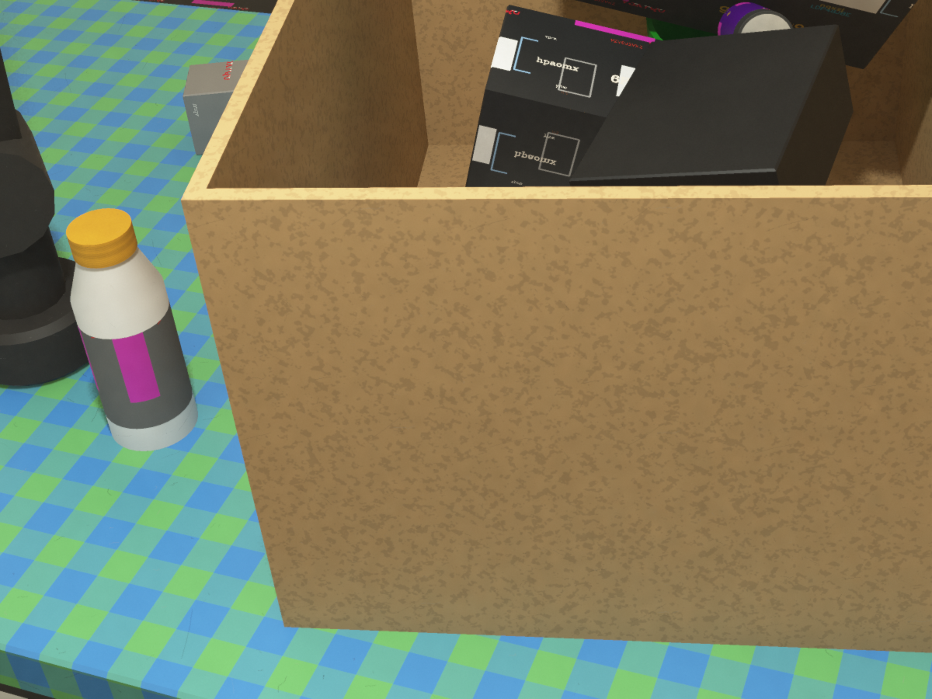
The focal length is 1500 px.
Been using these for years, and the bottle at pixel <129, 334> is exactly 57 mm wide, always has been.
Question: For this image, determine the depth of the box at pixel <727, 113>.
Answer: about 755 mm

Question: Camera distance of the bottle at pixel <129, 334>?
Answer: about 920 mm

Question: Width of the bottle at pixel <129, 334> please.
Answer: 57 mm

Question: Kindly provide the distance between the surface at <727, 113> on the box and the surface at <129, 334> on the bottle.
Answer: about 393 mm

